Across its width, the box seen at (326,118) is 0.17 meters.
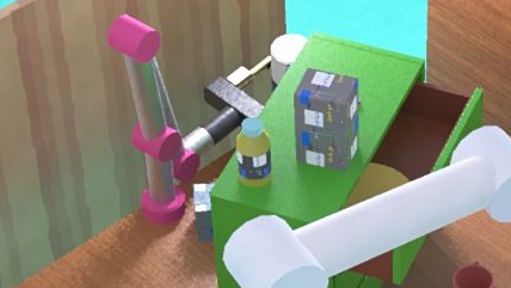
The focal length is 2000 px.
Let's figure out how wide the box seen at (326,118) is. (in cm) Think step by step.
Physical span = 17.0 cm (given)
So the width is 17.0 cm.
